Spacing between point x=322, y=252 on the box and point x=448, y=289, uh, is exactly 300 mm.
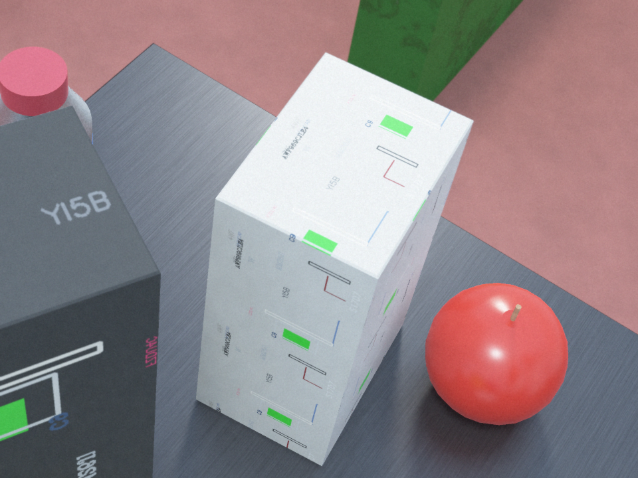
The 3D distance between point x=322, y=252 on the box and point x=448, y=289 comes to 300 mm.
